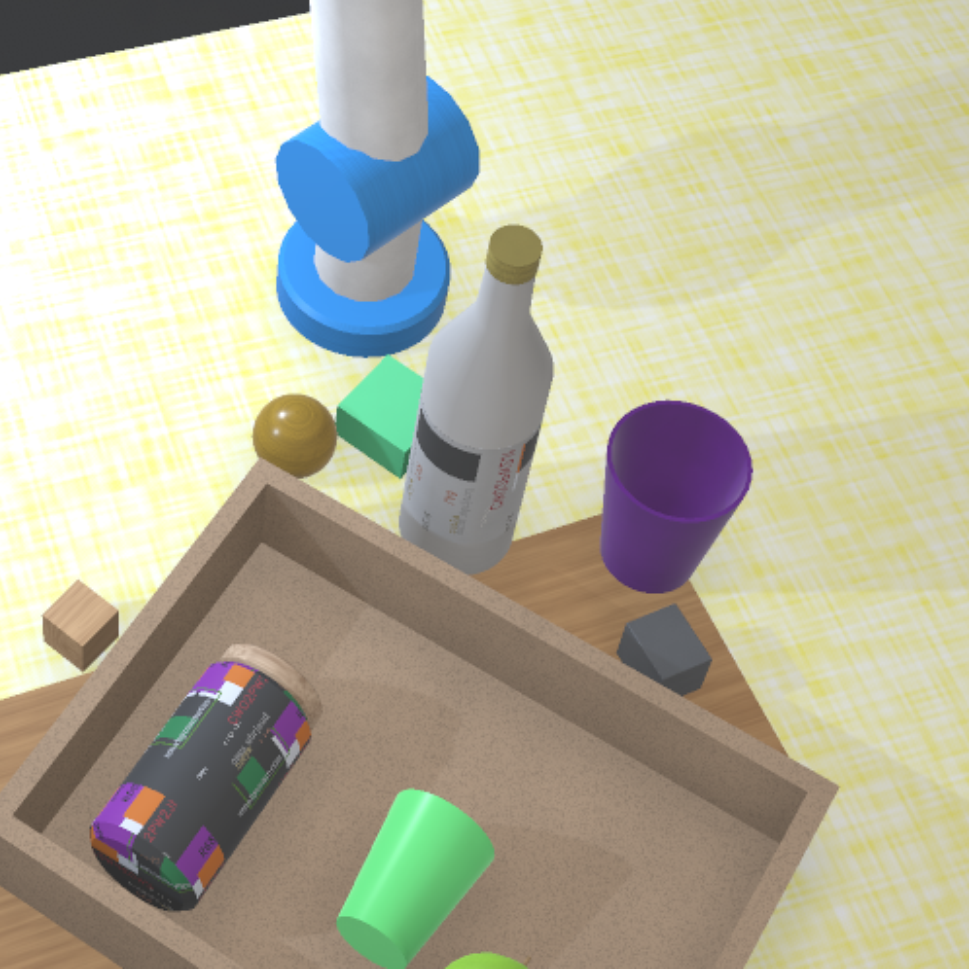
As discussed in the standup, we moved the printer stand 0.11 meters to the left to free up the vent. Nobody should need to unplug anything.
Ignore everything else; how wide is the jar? 0.07 meters.
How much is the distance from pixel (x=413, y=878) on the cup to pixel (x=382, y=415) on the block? 0.34 meters.
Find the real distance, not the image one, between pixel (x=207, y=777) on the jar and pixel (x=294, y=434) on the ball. 0.26 meters.
